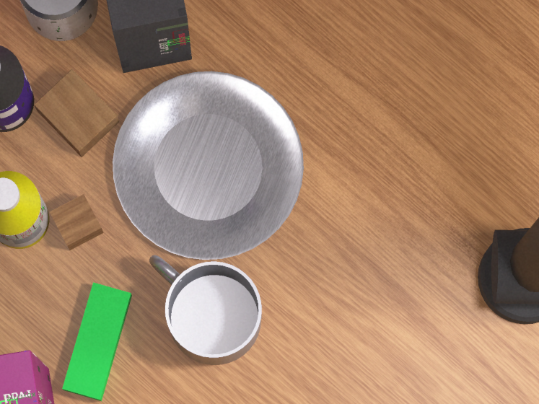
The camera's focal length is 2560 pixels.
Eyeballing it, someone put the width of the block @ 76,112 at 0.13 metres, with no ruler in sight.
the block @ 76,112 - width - 0.07 metres
